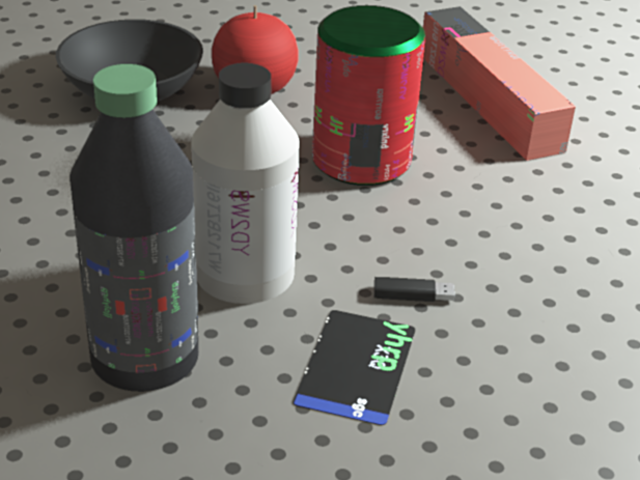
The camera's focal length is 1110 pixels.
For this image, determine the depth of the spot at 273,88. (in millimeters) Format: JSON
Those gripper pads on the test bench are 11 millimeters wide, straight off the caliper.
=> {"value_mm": 872}
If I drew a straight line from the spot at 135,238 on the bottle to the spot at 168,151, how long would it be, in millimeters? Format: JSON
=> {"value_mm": 47}
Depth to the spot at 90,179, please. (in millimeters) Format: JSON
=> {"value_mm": 549}
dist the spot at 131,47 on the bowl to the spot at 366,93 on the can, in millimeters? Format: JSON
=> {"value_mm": 265}
